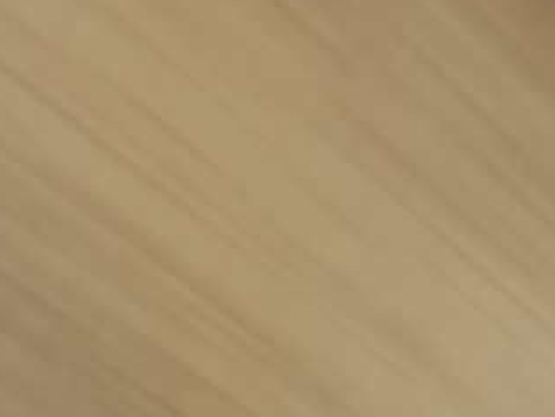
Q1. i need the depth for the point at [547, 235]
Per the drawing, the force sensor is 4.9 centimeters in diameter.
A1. 8.9 centimeters

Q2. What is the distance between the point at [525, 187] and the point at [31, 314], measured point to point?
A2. 5.4 centimeters

